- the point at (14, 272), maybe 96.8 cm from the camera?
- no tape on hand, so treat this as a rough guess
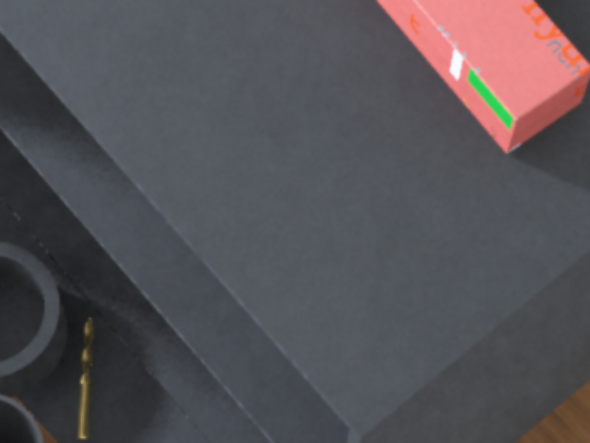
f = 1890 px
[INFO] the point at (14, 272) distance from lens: 127 cm
